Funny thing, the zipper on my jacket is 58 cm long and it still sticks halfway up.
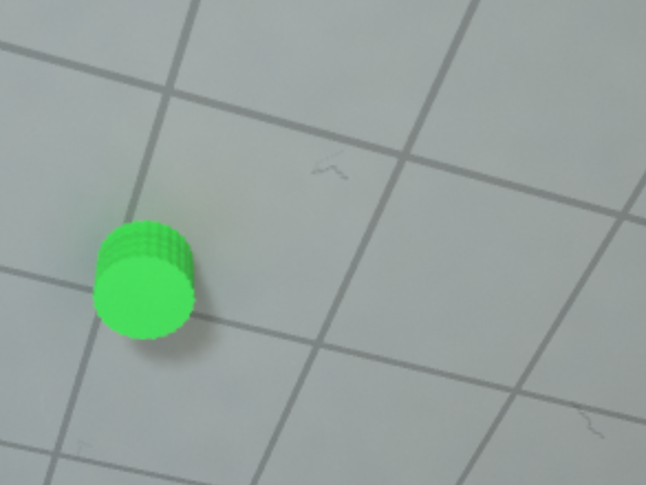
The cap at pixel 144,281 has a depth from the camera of 20.6 cm.
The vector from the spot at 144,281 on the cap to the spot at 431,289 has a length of 6.5 cm.
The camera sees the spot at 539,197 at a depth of 22.3 cm.
